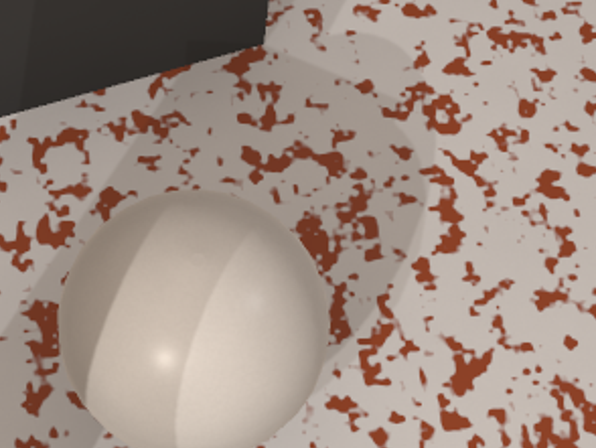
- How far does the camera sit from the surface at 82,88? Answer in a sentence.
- It's about 382 millimeters away.
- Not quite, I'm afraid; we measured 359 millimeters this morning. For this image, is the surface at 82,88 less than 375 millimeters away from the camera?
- Yes.
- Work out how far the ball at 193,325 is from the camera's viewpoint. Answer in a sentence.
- The depth is 278 millimeters.
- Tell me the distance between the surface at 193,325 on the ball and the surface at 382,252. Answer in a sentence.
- I get 80 millimeters.
